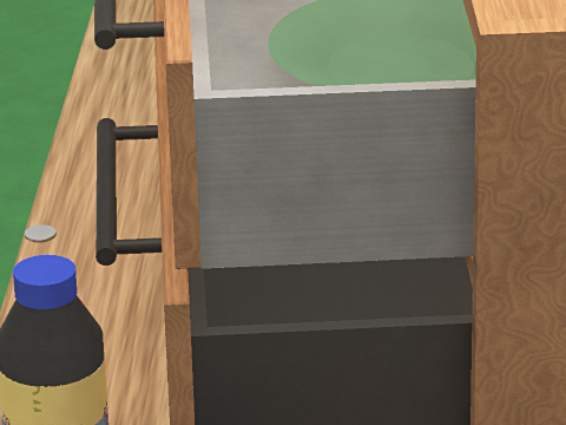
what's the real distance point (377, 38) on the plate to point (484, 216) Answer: 0.26 metres.
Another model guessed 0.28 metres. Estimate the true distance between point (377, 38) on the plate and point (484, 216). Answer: 0.26 metres.
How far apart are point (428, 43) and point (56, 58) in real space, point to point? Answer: 2.47 metres.
